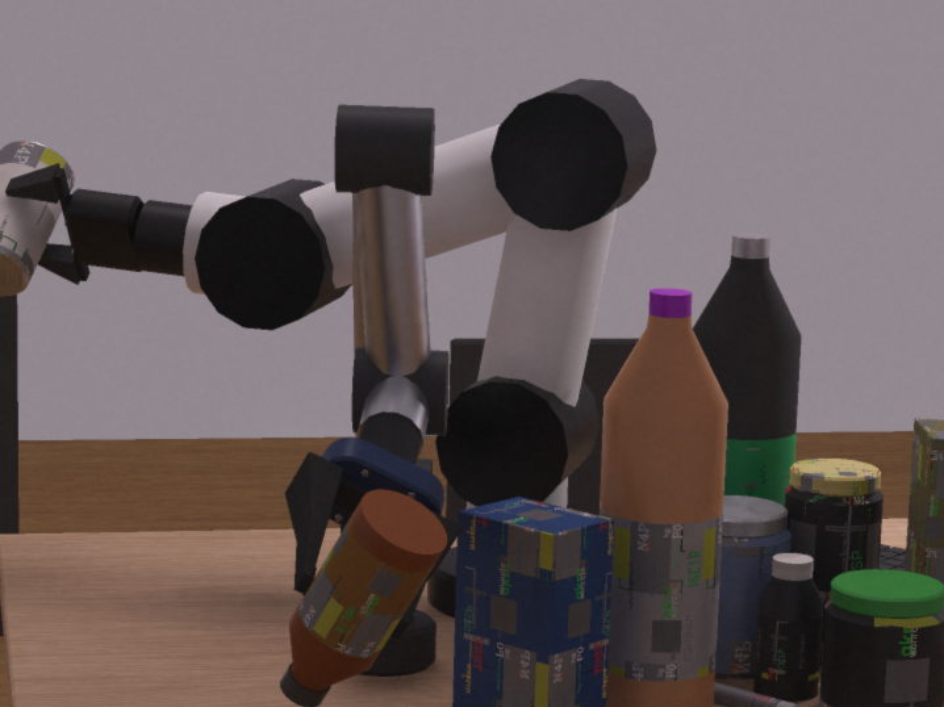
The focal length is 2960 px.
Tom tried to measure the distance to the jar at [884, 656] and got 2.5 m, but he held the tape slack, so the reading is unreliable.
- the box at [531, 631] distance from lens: 2 m.
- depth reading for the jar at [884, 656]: 2.1 m.
